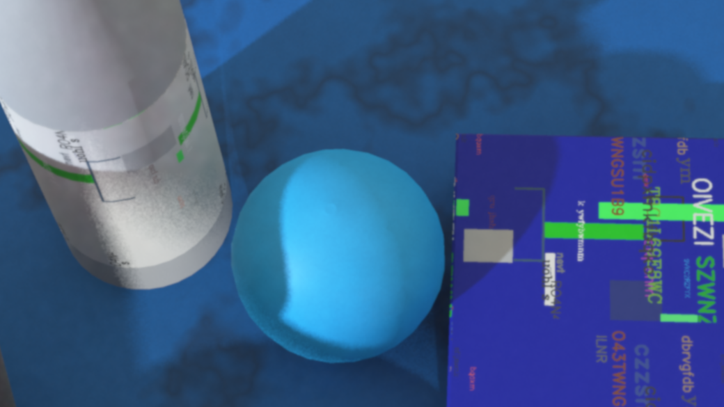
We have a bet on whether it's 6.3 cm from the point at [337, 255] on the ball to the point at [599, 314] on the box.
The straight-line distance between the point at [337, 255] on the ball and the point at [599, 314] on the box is 7.2 cm.
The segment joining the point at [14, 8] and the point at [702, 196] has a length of 19.4 cm.
